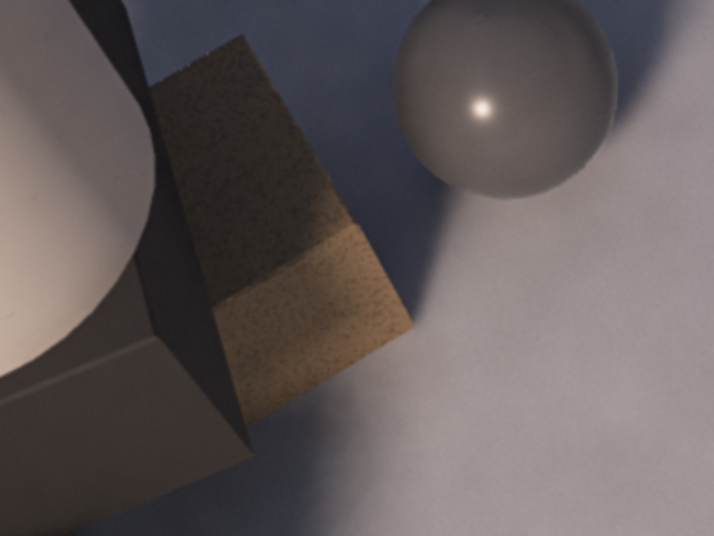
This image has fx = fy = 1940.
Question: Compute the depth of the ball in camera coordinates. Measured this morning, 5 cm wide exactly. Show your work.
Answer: True size ≈ 5.0 cm, as given
Opposite edges: (425, 6), (584, 166)
Size in pixels = √((584 − 425)² + (166 − 6)²) = 226 px
Depth = focal length × true size / size in pixels = 1940 × 5.0 / 226 = 42.9 cm
